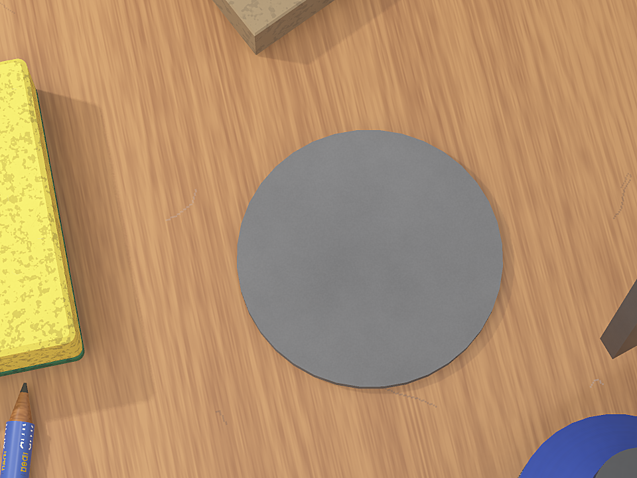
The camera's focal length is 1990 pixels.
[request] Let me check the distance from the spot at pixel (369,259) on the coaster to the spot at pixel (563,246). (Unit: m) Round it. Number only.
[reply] 0.07
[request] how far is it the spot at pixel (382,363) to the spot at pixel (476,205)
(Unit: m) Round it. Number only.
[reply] 0.07
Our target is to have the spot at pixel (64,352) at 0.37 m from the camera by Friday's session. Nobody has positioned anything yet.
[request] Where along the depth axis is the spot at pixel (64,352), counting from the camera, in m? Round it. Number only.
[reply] 0.73
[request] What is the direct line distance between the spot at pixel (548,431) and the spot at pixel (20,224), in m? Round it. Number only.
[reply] 0.21
